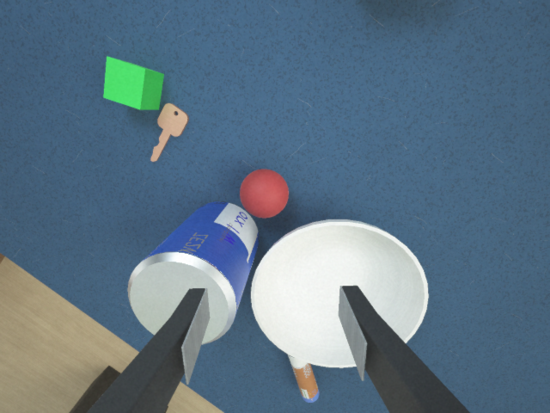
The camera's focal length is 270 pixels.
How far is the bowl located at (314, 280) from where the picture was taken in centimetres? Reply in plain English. It's 28.5cm away.
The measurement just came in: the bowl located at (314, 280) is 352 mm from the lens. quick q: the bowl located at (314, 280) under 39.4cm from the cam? yes
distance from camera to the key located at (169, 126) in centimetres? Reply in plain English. 30.6cm.
